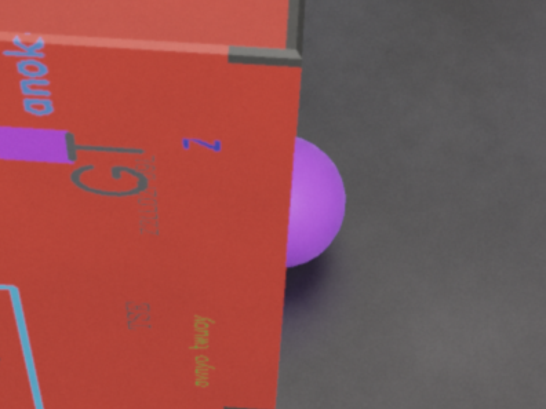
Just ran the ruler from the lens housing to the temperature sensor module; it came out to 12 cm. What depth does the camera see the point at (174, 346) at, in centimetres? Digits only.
28.1
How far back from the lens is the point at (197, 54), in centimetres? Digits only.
20.9
